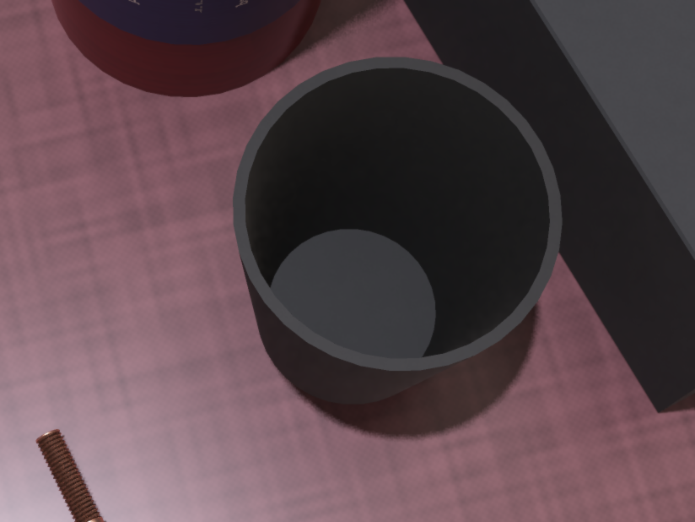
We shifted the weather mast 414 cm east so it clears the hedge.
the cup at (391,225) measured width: 8 cm
